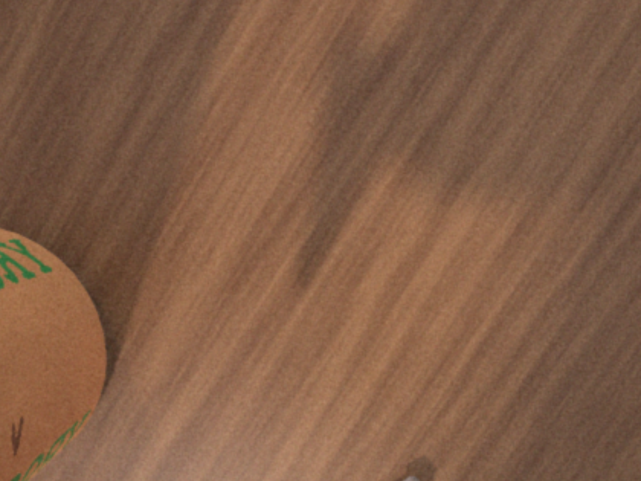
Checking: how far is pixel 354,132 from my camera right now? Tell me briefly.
Somewhere near 0.173 meters.
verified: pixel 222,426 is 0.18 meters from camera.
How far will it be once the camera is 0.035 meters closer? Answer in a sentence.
Going by the figure you gave, it's 0.145 meters.
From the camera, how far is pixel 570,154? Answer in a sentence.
The camera is 0.166 meters from pixel 570,154.
